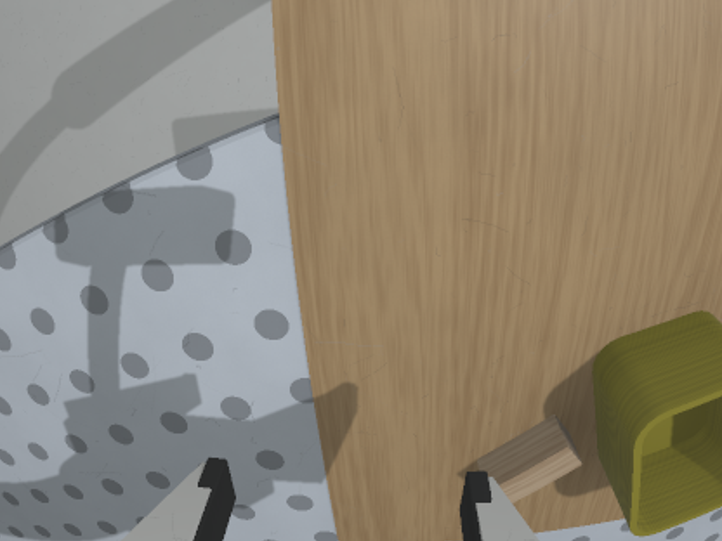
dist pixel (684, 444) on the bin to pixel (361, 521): 187 mm
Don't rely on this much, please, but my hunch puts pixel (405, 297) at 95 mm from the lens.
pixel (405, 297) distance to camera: 199 mm
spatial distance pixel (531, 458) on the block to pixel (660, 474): 82 mm
